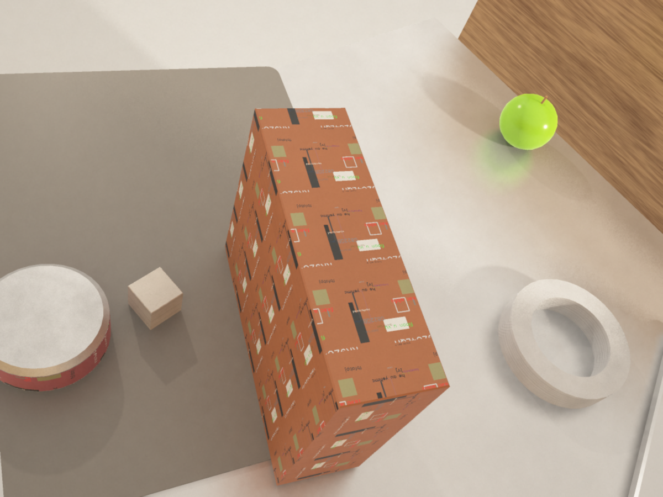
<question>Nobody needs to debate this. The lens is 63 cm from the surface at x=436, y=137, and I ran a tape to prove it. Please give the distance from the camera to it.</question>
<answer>63 cm</answer>
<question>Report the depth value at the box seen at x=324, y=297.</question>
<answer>roughly 30.8 cm</answer>
